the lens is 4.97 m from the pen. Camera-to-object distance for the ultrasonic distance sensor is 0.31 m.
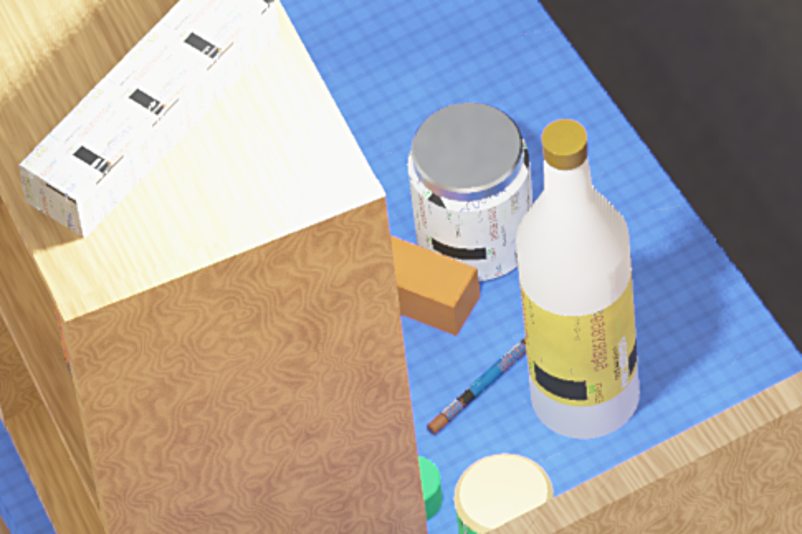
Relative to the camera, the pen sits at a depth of 4.97 m.
